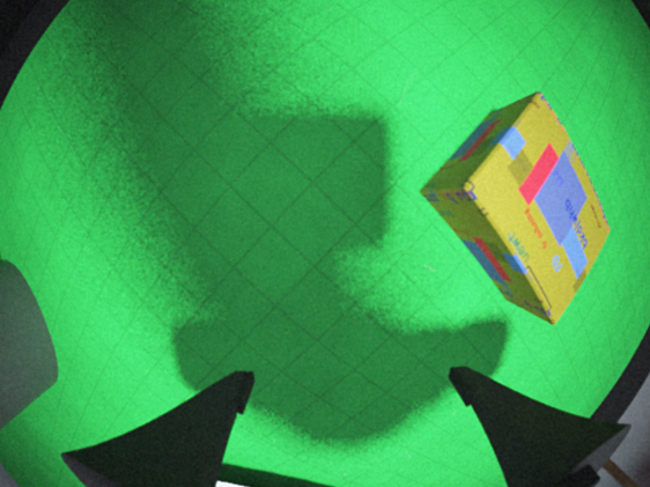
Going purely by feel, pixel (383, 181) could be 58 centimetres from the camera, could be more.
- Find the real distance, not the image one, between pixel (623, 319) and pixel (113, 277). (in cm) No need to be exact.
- 32 centimetres.
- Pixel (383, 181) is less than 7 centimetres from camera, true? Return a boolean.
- False
